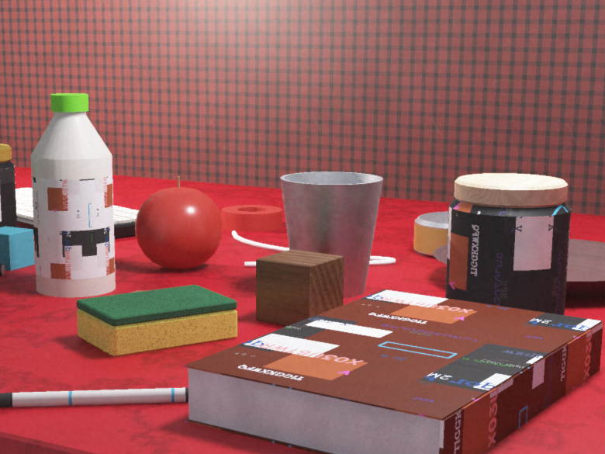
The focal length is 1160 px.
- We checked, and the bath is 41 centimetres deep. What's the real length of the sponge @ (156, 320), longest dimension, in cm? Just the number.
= 11
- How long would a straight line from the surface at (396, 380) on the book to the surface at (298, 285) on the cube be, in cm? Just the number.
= 23.8
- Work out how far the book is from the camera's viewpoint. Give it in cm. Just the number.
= 61.6
